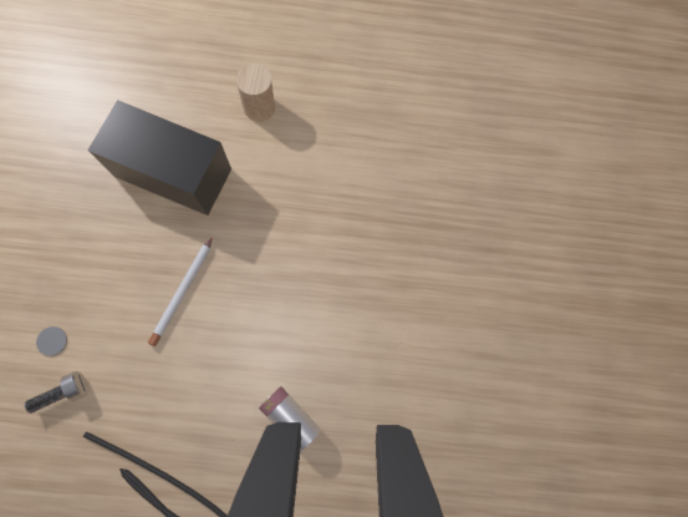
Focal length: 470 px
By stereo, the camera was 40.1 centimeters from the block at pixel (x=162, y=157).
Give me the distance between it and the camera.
40.1 centimeters
